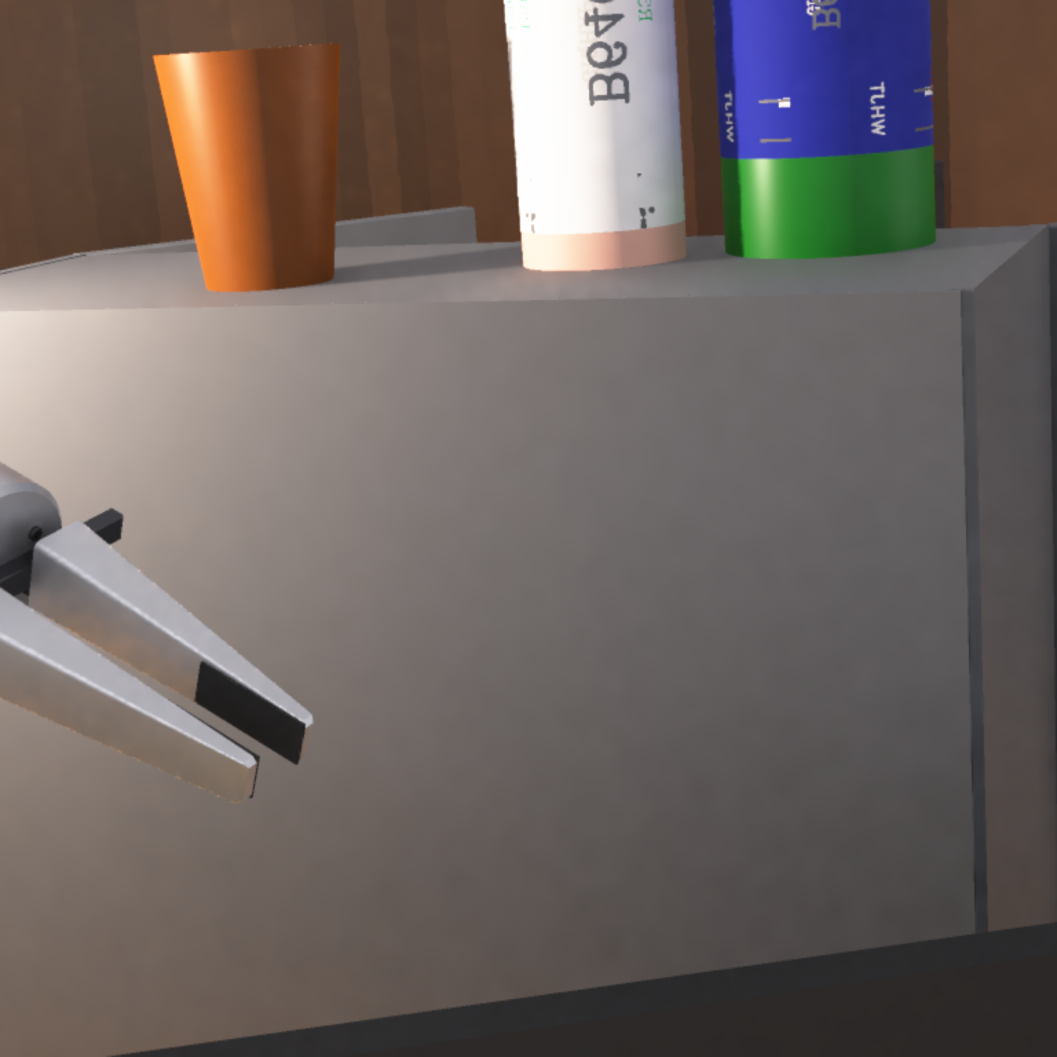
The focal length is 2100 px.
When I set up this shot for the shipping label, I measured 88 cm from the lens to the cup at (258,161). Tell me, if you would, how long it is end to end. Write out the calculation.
Distance from the camera = 88.0 cm, as given
Opposite edges: (246, 50), (262, 289)
Size in the image = sqrt((262 - 246)**2 + (289 - 50)**2) = 240 px
Real size = distance from the camera * size in the image / focal length = 88.0 * 240 / 2100 = 10.1 cm
